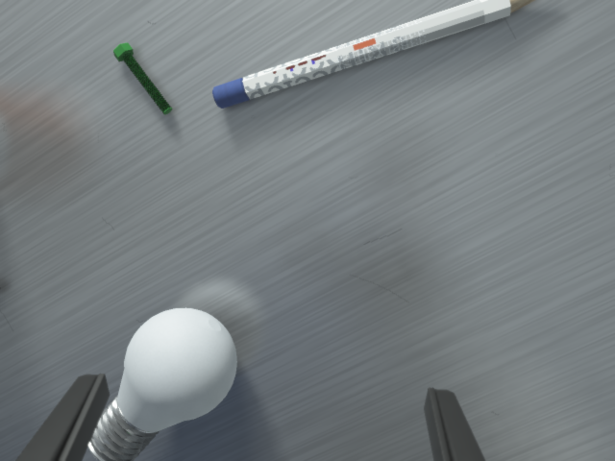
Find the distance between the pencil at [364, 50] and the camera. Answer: Looks like 22.5 cm.
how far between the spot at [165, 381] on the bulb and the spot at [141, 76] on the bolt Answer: ~13.5 cm
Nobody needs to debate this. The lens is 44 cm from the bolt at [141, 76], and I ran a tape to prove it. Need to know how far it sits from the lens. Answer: 44 cm, as you mentioned.
